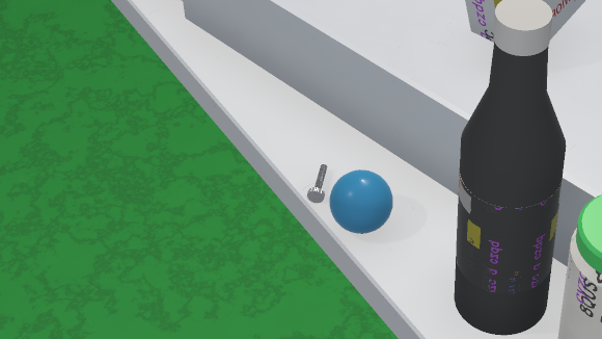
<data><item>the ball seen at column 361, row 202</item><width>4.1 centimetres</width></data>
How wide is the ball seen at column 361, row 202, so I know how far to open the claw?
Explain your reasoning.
Real span = 4.1 cm, as given
No estimate is needed, so the answer is 4.1 cm.
